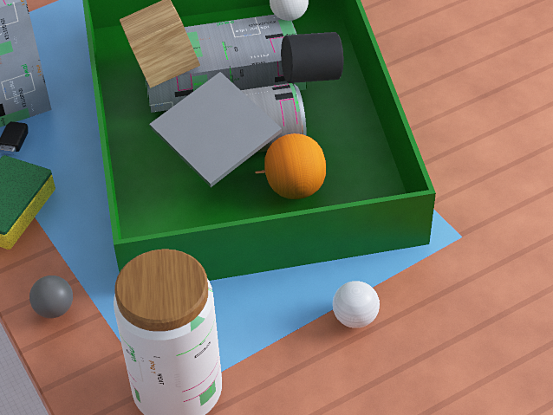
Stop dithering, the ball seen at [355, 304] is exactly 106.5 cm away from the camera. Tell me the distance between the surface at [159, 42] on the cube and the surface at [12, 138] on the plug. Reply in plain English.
Straight-line distance, the surface at [159, 42] on the cube to the surface at [12, 138] on the plug: 20.1 cm.
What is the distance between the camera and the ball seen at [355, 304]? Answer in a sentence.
The ball seen at [355, 304] has a depth from the camera of 106.5 cm.
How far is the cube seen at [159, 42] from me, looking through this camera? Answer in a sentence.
Along the camera's viewing axis, the cube seen at [159, 42] is 121.8 cm out.
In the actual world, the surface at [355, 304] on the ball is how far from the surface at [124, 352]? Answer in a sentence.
The segment joining the surface at [355, 304] on the ball and the surface at [124, 352] has a length of 22.6 cm.
